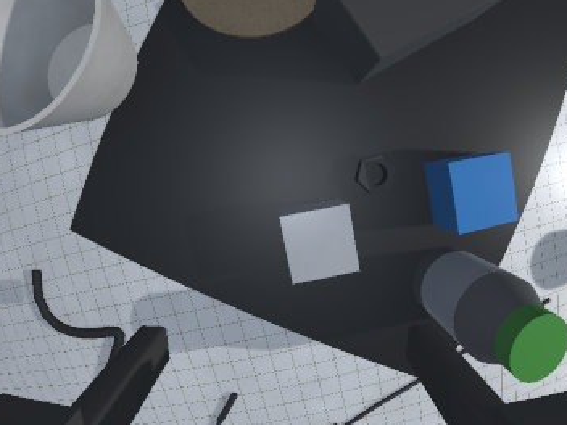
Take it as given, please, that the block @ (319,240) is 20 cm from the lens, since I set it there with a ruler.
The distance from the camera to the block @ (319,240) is 20 cm.
